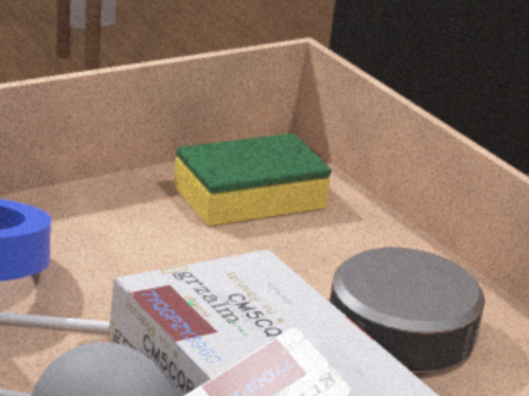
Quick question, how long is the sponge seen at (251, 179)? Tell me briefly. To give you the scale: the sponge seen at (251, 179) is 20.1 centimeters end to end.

From what you told me, 20.1 centimeters.

